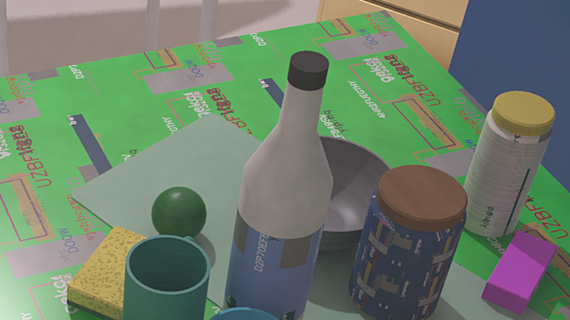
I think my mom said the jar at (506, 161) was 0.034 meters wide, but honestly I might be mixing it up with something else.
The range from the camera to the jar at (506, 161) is 1.083 meters.
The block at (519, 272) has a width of 0.043 meters.
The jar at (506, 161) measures 0.063 meters across.
